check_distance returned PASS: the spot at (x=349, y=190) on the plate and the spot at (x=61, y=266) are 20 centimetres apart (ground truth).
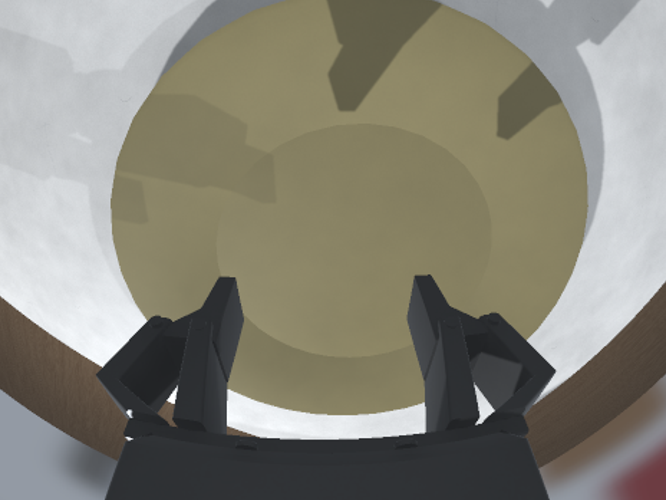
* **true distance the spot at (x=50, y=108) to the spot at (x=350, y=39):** 16 centimetres
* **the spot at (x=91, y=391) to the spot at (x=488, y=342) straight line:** 279 centimetres
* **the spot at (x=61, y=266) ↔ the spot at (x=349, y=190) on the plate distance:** 20 centimetres
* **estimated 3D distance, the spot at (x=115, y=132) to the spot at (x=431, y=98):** 15 centimetres
